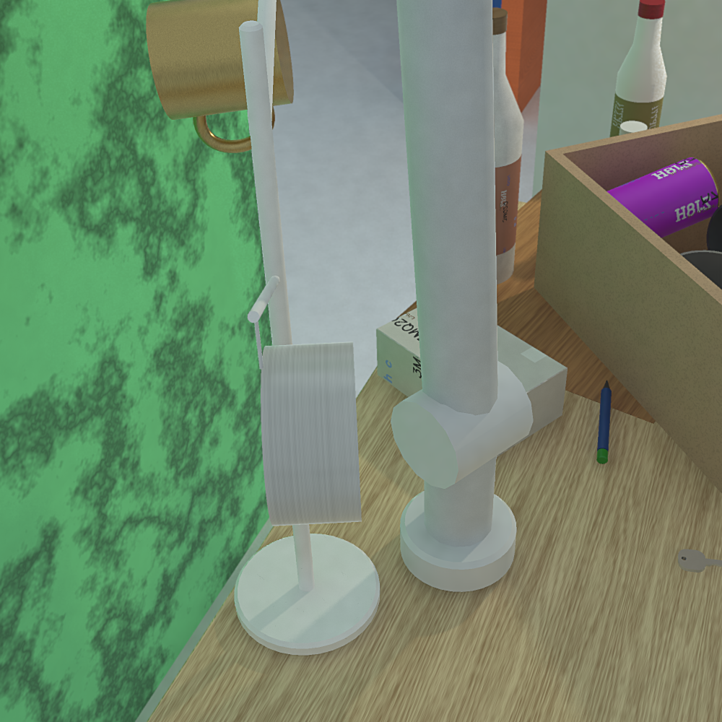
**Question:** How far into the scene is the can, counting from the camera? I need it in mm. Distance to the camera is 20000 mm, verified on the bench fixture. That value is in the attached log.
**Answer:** Roughly 1037 mm. The 20000 mm figure must have the wrong number or unit.

